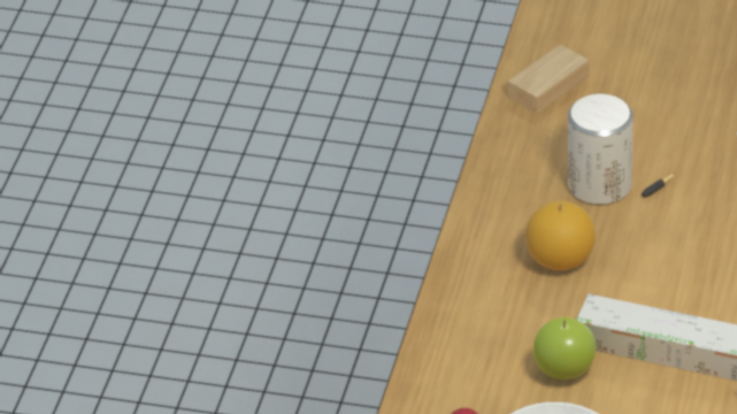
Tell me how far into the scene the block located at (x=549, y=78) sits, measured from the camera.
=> 4.2 m
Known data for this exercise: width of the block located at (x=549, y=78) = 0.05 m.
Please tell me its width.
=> 0.05 m
